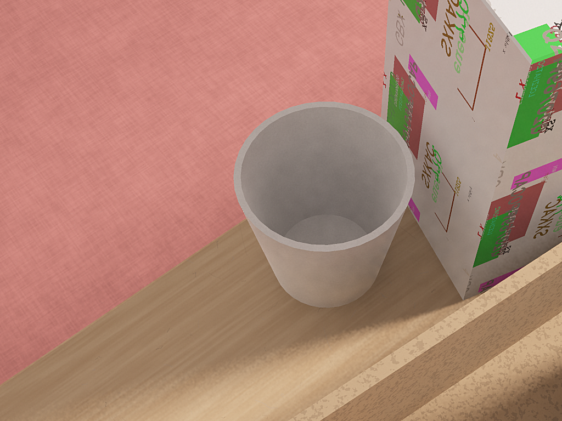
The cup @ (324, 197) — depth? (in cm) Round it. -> 41
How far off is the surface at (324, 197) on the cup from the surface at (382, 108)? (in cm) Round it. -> 5
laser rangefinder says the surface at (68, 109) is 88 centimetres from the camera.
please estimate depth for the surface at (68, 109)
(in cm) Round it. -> 88
